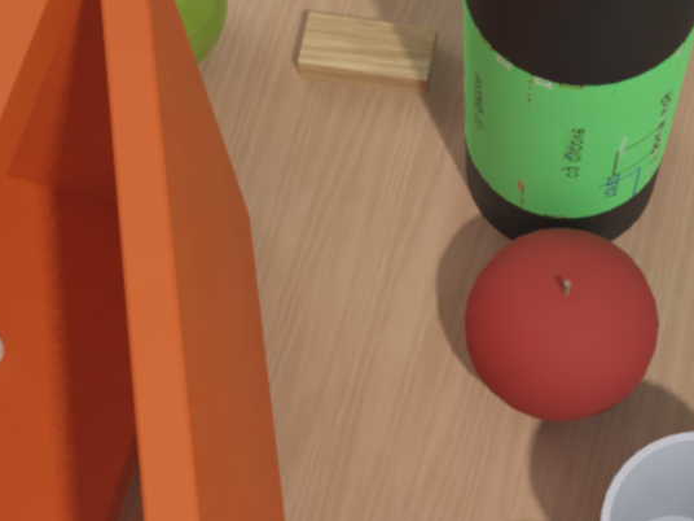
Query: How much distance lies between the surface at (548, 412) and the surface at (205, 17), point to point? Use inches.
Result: 9.2 inches
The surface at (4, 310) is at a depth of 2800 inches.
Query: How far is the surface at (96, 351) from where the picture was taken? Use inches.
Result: Estimated at 25.6 inches.
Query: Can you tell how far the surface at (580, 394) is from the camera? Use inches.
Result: It's 23.1 inches away.
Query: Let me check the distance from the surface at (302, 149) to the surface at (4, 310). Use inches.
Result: Just about 6 inches.
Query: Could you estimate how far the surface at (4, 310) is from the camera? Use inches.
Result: Roughly 26 inches. The 2800 inches figure must have the wrong number or unit.
